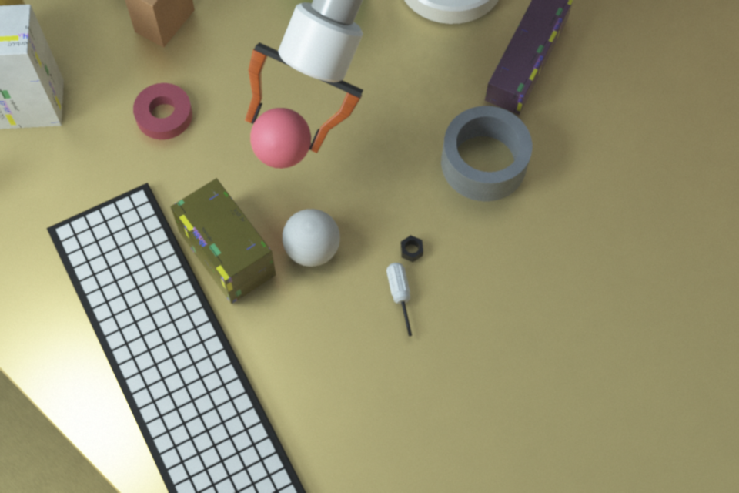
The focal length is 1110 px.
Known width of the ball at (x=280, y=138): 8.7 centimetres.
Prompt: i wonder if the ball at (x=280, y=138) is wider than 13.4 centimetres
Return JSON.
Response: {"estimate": false}

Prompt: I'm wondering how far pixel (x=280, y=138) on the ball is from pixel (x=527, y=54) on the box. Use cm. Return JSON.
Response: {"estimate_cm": 50.8}

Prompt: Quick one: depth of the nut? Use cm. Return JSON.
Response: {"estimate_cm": 179.4}

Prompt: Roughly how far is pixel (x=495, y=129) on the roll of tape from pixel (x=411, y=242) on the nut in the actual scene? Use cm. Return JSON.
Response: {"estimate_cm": 24.5}

